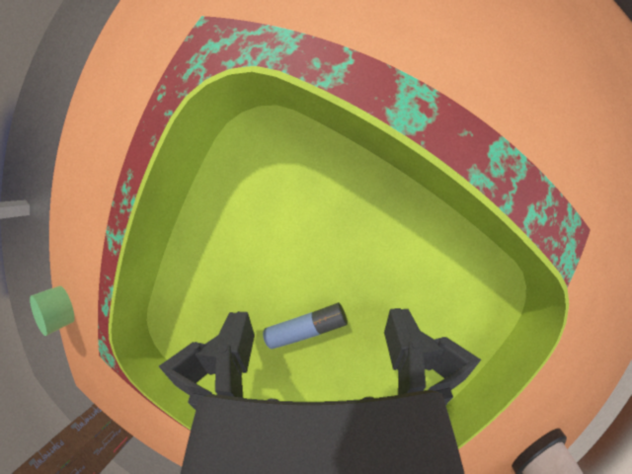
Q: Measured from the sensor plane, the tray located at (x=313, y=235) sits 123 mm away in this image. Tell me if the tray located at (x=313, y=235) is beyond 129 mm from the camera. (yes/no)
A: No.
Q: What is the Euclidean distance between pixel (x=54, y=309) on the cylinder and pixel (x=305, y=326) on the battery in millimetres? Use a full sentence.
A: Taking depth into account, pixel (x=54, y=309) on the cylinder and pixel (x=305, y=326) on the battery are 273 mm apart.
